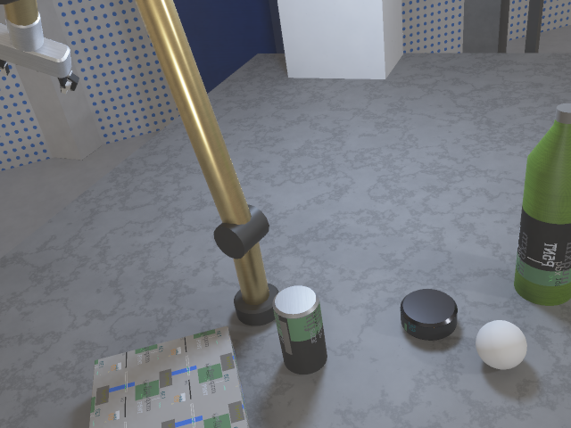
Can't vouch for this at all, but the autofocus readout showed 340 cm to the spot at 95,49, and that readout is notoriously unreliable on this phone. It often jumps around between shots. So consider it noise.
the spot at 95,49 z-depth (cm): 298.2
